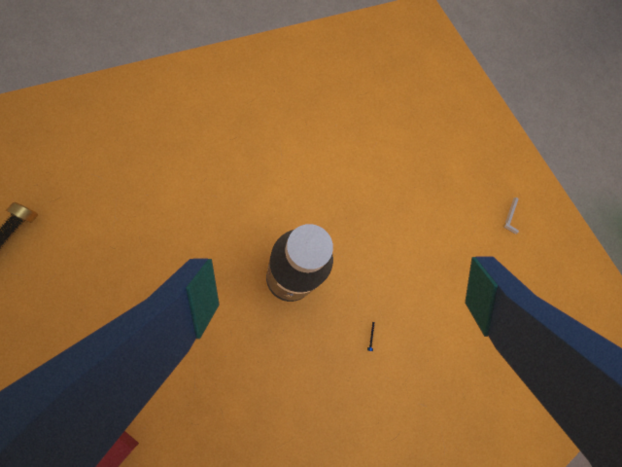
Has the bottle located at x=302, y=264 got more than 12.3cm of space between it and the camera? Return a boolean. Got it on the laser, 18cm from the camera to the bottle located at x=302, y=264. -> true
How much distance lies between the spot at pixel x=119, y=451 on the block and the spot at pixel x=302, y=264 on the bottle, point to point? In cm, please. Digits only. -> 16.2
